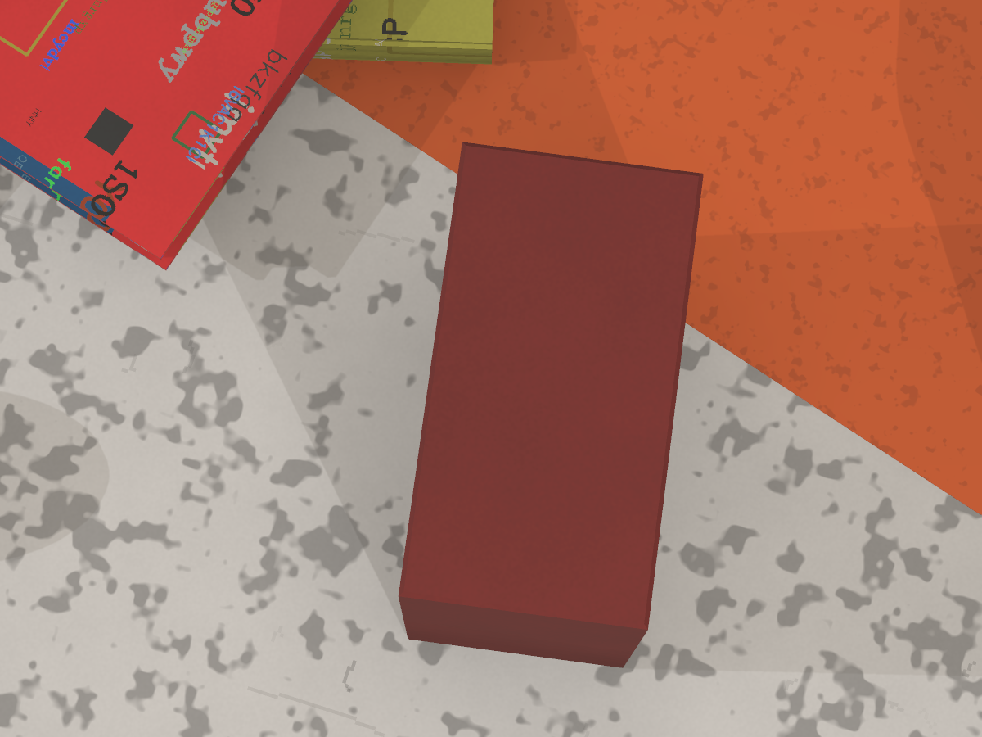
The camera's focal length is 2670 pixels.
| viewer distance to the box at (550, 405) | 445 mm |
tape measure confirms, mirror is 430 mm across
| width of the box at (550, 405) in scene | 41 mm |
